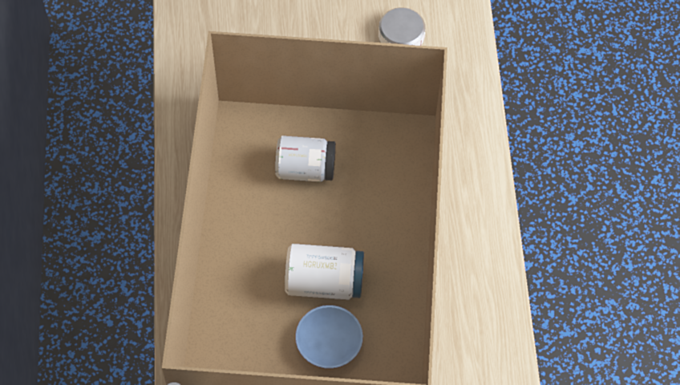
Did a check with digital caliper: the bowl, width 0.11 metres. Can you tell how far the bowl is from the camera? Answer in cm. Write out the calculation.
True size = 11.0 cm (as stated)
Edges: (296, 336), (362, 336)
Apparent size = 362 - 296 = 66 px
Focal length ~ 1490 px
Distance = focal length * true size / apparent size = 1490 * 11.0 / 66 = 248.3 cm
